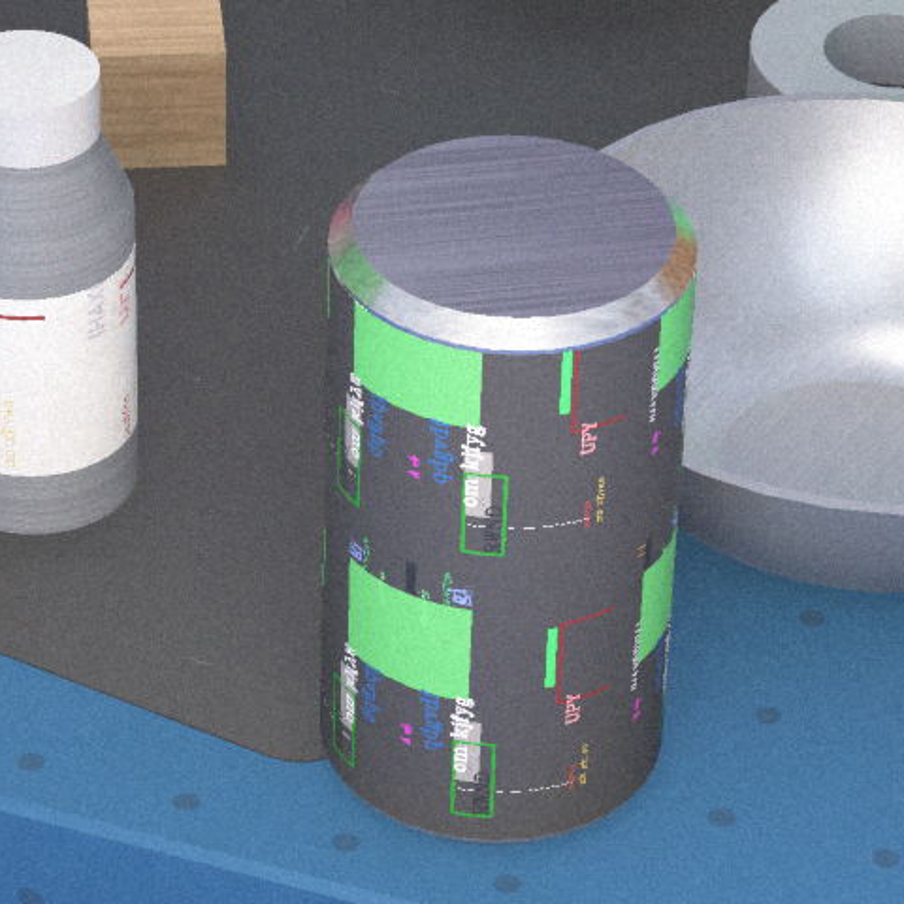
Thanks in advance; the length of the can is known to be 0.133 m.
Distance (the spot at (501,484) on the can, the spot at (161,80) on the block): 0.252 m
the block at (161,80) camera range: 1.036 m
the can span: 0.133 m
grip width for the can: 0.064 m
